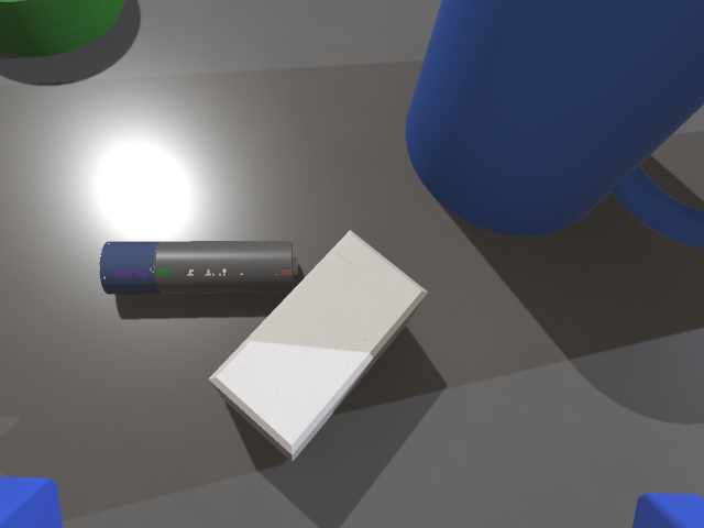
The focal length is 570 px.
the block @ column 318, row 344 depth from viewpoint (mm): 129
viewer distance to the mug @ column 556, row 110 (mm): 125
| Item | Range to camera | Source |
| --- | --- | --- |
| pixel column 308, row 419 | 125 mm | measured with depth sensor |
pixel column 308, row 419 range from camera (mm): 125
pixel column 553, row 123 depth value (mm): 131
